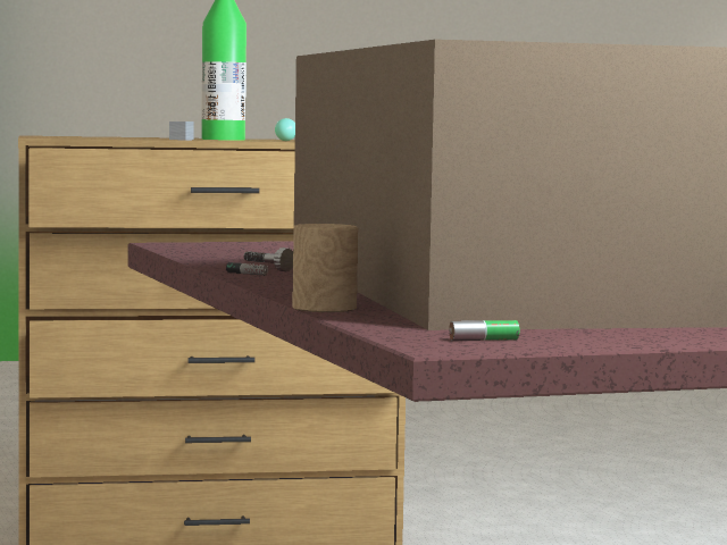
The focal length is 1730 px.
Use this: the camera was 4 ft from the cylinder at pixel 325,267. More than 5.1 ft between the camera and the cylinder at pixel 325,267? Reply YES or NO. NO.
